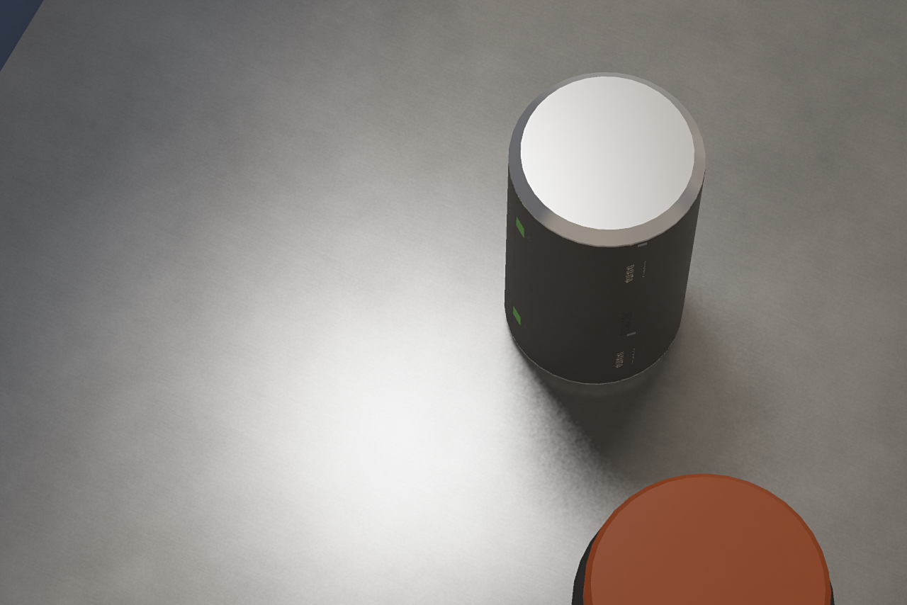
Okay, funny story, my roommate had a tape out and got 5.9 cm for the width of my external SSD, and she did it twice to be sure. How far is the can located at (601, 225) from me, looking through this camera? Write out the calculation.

Actual size: about 6.4 cm
Endpoints: (507, 225), (695, 231)
Size in pixels = sqrt((695 - 507)^2 + (231 - 225)^2) = 188 px
Focal length: about 2890 px
Depth = focal length * actual size / size in pixels = 2890 * 6.4 / 188 = 98.4 cm
